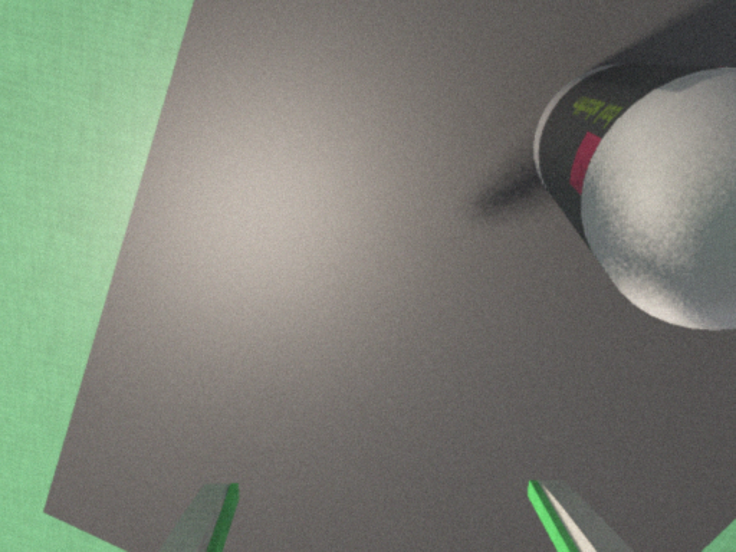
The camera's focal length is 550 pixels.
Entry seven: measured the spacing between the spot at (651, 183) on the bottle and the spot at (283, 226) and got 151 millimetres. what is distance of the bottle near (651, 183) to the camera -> 100 millimetres
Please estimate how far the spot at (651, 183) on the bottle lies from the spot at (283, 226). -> 151 millimetres
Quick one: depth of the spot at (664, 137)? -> 101 millimetres
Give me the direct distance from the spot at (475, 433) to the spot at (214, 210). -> 149 millimetres
